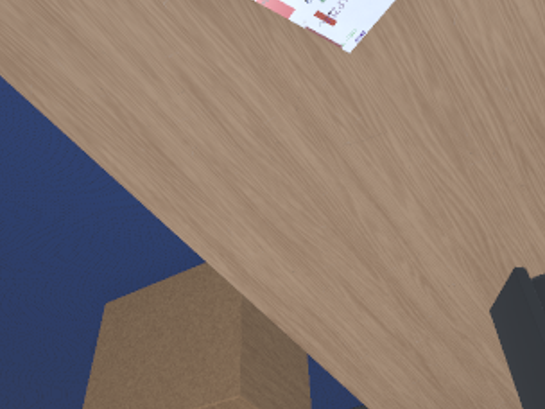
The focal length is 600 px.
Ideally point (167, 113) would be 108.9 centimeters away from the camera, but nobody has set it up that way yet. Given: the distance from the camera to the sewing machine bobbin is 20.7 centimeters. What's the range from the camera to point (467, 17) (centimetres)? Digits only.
41

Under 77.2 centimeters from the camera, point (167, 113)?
Yes.

